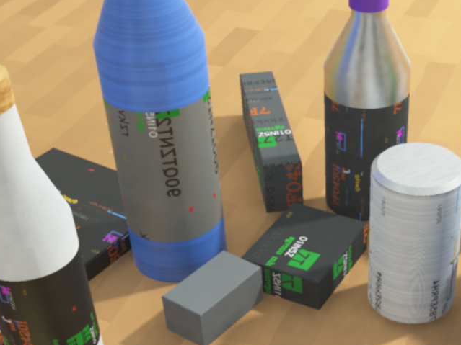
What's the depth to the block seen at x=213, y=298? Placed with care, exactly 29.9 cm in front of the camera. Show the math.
Depth = 29.9 cm (given)
There's nothing to calculate: the depth is 29.9 cm.
